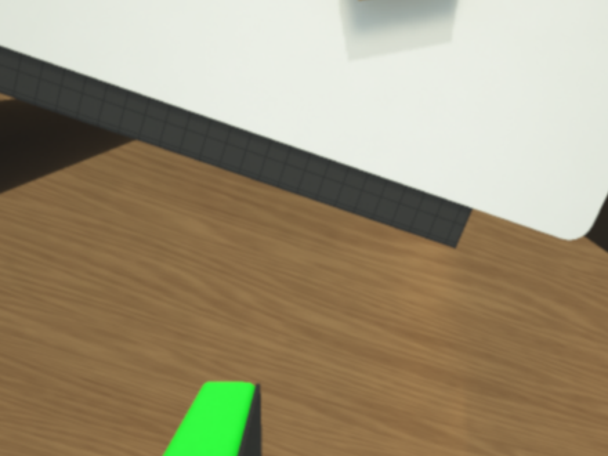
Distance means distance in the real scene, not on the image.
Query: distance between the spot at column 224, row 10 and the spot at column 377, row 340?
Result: approximately 1.127 metres
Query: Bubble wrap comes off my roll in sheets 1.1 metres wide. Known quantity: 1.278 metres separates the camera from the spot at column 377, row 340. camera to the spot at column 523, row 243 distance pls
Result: approximately 1.184 metres
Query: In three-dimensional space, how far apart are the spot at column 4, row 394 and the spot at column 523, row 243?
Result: approximately 1.3 metres
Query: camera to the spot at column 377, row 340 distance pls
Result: 1.278 metres
